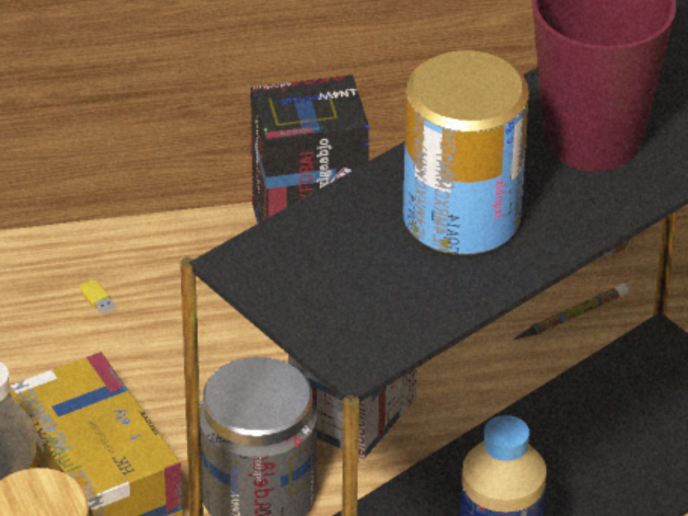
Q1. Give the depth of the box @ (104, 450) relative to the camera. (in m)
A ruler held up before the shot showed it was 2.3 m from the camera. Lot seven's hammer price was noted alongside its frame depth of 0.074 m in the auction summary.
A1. 2.3 m

